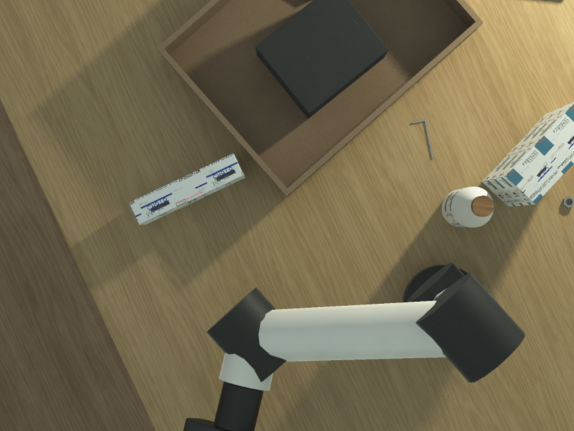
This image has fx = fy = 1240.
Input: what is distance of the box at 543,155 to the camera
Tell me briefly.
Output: Close to 174 cm.
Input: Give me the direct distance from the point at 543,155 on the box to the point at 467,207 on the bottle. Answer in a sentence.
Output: It's about 13 cm.
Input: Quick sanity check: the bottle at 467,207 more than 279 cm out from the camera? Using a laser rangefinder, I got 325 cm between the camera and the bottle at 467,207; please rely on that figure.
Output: yes
